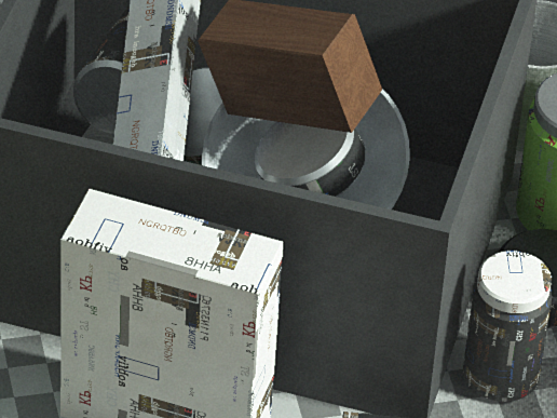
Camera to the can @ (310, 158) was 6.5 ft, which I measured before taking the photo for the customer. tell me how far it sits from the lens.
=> 6.5 ft
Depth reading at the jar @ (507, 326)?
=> roughly 6.4 ft
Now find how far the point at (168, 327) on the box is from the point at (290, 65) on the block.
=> roughly 0.6 ft
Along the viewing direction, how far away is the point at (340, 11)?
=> roughly 6.8 ft
